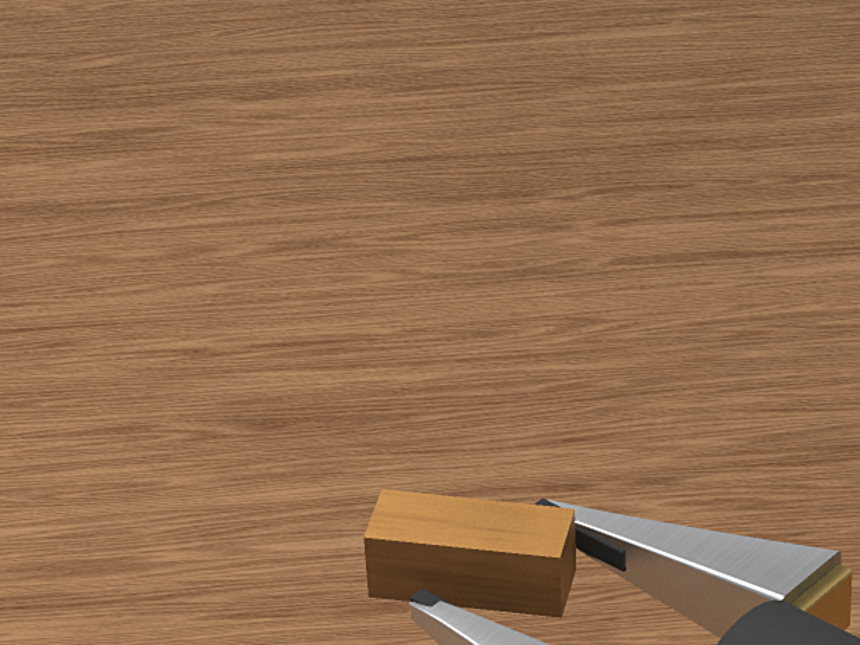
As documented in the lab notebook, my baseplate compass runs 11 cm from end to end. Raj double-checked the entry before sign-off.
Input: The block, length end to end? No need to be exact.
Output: 6 cm
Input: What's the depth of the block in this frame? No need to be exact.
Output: 103 cm
